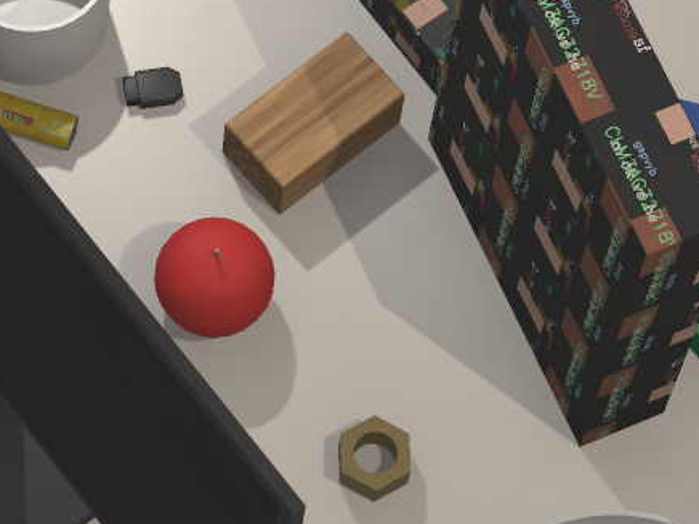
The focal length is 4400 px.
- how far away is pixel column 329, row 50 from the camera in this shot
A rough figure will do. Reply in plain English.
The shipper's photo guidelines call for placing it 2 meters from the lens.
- The depth is 2.5 meters.
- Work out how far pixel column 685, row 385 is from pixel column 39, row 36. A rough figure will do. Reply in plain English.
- Straight line: 0.4 meters.
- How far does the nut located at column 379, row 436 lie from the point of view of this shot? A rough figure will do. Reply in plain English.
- I'd say 2.5 meters.
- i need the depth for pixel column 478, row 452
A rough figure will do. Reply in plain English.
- Roughly 2.5 meters from the viewpoint.
